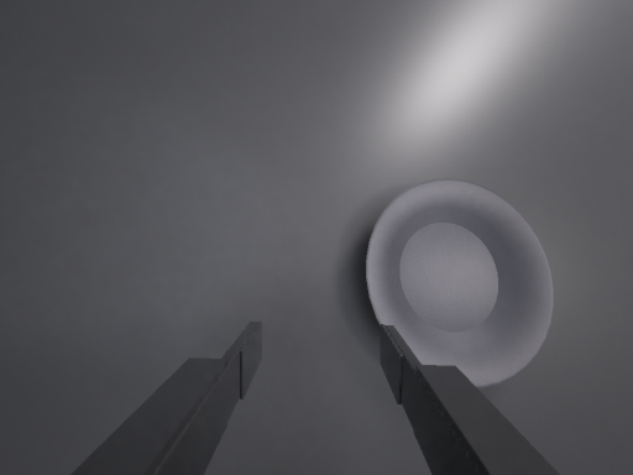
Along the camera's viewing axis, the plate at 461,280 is 231 mm out.
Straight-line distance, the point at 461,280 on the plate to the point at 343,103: 233 mm.
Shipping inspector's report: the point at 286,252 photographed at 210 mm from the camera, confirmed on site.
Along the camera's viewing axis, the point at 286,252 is 210 mm out.
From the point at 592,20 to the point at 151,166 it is 657 mm.
